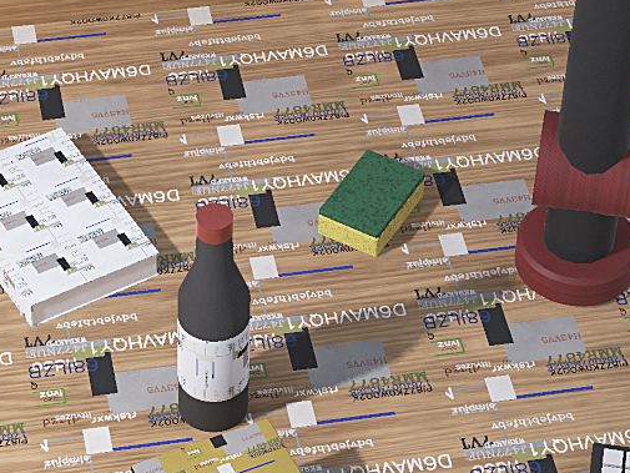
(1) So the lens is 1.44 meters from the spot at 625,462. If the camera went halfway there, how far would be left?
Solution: 0.72 meters
